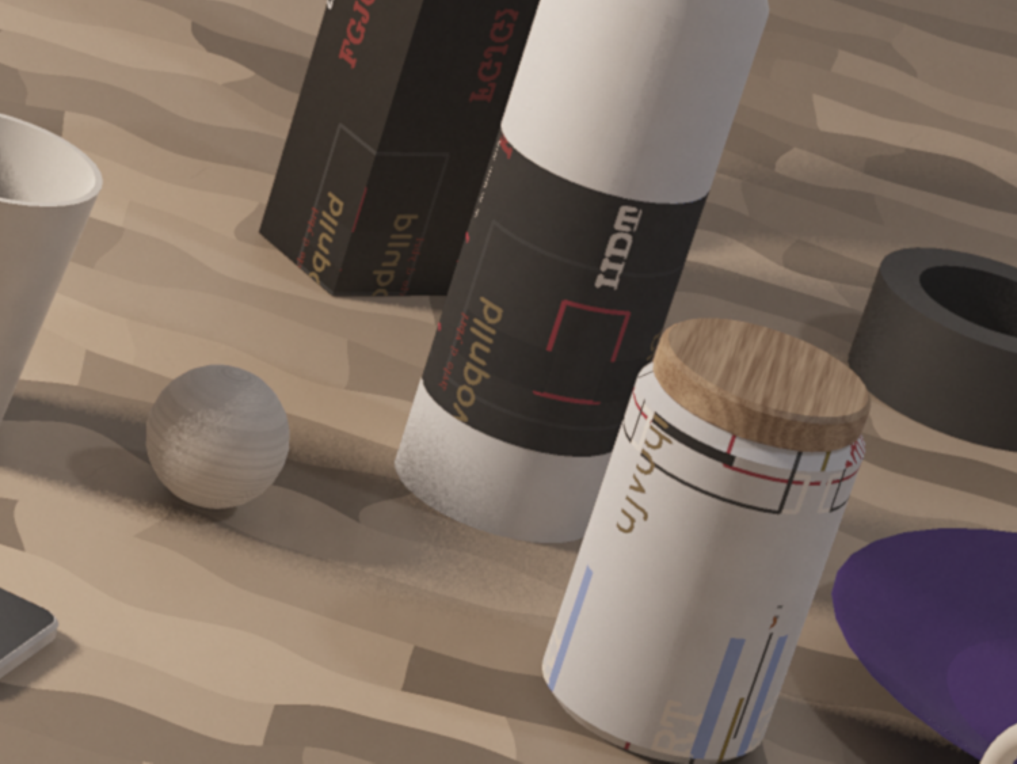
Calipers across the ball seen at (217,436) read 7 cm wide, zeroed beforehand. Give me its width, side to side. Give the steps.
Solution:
Physical size = 7.0 cm (your figure)
So the width is 7.0 cm.
